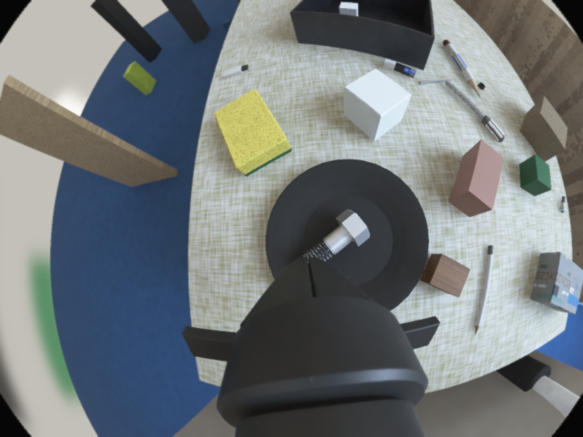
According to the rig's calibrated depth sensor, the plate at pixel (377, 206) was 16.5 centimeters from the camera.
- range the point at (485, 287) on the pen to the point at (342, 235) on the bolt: 15.2 centimeters
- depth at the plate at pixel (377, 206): 16.5 centimeters
